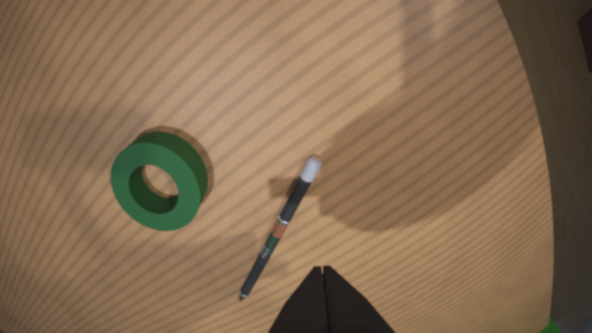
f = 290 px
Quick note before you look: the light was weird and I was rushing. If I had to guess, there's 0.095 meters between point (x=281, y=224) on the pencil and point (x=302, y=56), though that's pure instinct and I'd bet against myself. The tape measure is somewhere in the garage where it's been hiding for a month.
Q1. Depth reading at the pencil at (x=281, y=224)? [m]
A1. 0.175 meters

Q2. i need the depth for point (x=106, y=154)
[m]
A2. 0.158 meters

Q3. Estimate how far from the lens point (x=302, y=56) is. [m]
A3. 0.141 meters

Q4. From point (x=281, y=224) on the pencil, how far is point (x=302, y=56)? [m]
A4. 0.099 meters

